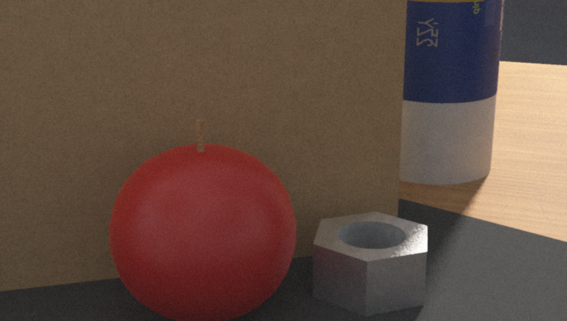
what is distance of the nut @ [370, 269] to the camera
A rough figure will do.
0.28 m
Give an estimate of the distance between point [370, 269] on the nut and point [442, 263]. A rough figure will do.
0.06 m
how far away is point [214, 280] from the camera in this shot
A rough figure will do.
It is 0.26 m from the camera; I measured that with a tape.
0.26 m
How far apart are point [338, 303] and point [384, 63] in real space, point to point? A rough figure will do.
0.09 m
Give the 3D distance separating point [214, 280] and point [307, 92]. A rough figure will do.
0.09 m
